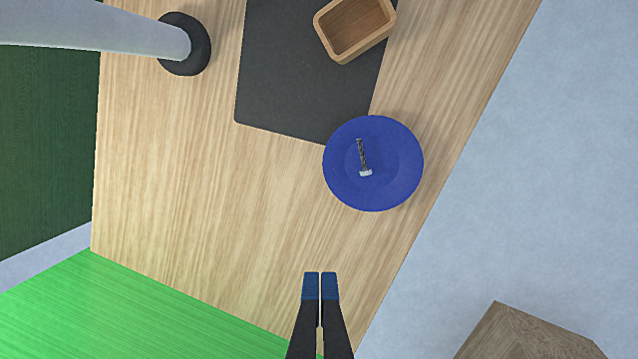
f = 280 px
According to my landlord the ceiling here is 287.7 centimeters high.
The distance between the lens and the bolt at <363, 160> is 42.5 centimeters.
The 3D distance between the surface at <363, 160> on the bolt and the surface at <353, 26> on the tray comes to 18.6 centimeters.
